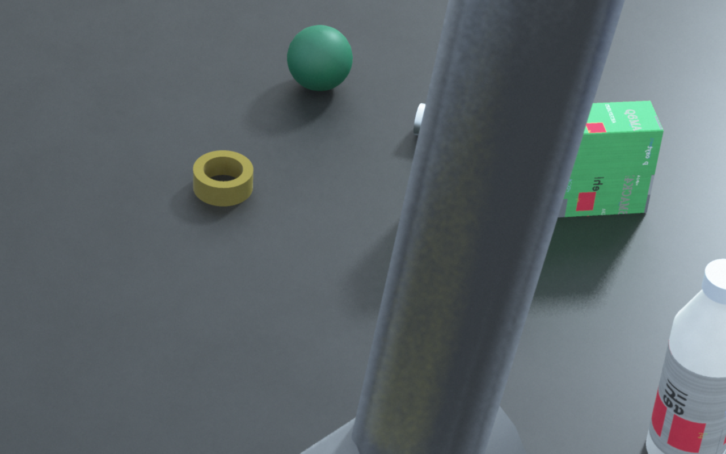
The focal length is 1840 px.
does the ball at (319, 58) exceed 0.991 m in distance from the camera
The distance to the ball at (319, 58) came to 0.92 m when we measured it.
no
